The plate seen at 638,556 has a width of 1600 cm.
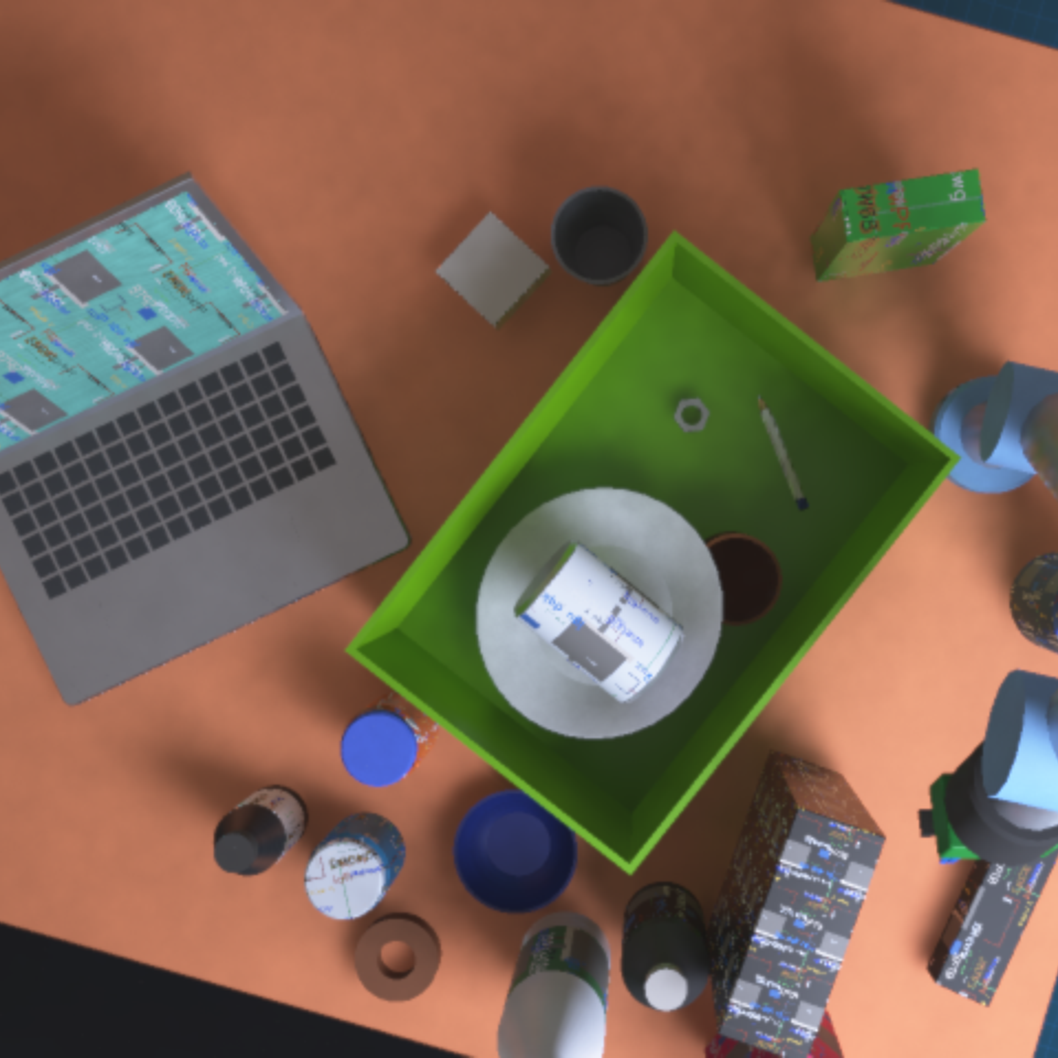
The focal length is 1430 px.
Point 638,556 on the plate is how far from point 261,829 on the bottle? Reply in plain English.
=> The distance is about 35.8 cm.
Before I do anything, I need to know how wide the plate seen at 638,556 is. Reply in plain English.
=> About 19.3 cm, going by the photo. Is 1600 cm a typo?
